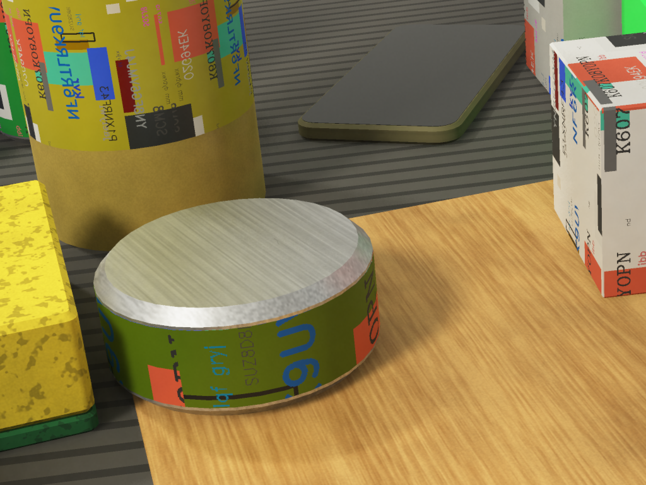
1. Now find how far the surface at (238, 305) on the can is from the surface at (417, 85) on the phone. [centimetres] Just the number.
27
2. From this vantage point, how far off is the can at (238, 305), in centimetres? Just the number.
37.2
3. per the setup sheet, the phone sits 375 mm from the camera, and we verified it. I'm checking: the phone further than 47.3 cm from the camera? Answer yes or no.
no
